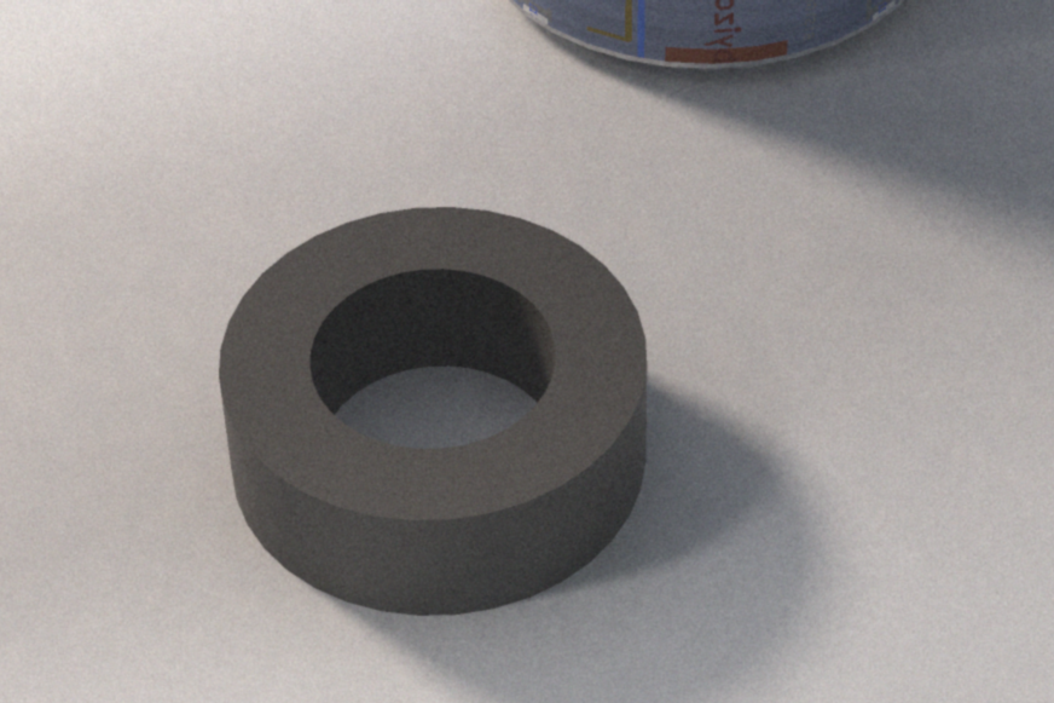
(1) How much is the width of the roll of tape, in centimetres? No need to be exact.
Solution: 5 cm
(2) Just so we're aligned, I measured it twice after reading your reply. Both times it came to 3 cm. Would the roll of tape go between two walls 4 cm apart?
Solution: yes
